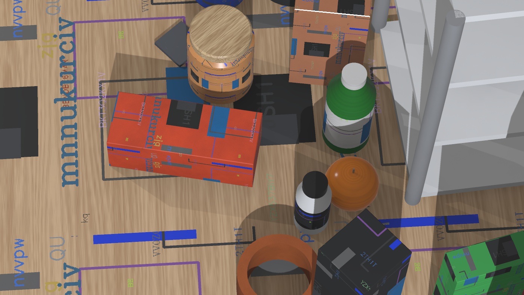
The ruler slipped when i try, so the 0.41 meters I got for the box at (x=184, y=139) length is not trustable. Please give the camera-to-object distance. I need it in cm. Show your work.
Real size ≈ 18.2 cm
Opposite edges: (110, 127), (258, 150)
Size in the image = √((258 − 110)² + (150 − 127)²) = 150 px
Focal length ≈ 1690 px
Distance = focal length × real size ÷ size in the image = 1690 × 18.2 ÷ 150 = 205.1 cm
